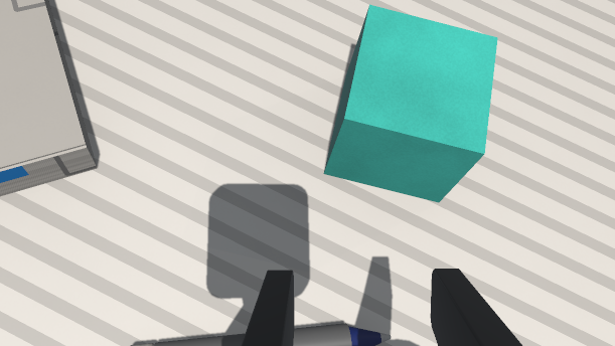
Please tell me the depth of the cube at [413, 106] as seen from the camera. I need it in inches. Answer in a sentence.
It's roughly 8.3 in from the lens.
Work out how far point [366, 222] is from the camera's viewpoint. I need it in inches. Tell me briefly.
Close to 9.7 in.
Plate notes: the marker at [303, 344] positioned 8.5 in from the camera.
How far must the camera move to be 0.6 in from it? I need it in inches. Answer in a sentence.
It works out to 7.9 in.
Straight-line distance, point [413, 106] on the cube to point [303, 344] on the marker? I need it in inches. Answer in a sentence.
It comes to 3.7 in.
